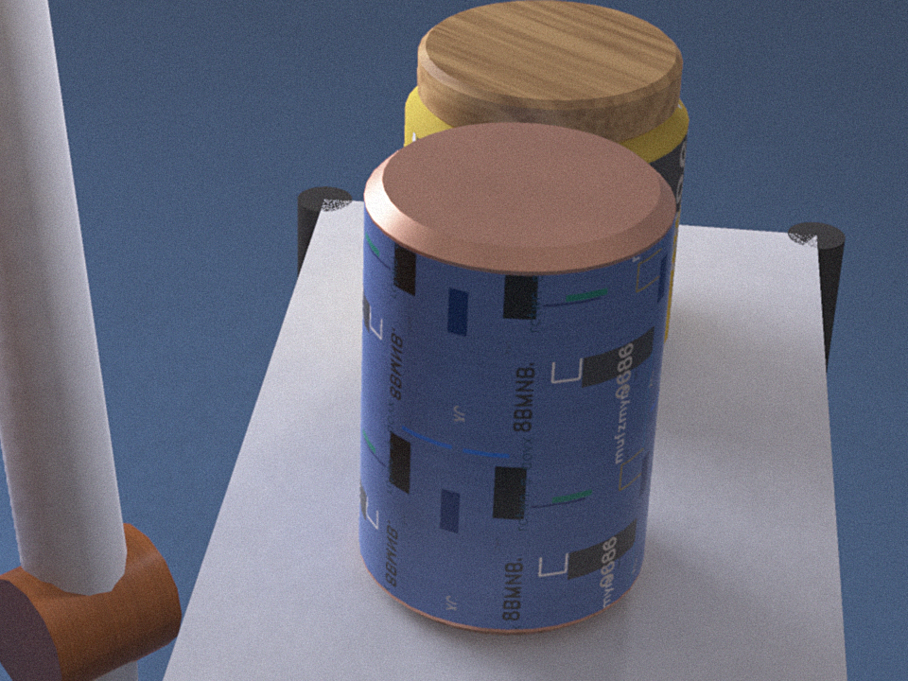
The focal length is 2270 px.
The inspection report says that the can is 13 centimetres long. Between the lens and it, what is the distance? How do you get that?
True size = 13.0 cm, as given
Edge pixels: (506, 635), (522, 123)
Size in pixels = sqrt((522 - 506)^2 + (635 - 123)^2) = 512 px
Distance = focal length * true size / size in pixels = 2270 * 13.0 / 512 = 57.6 cm
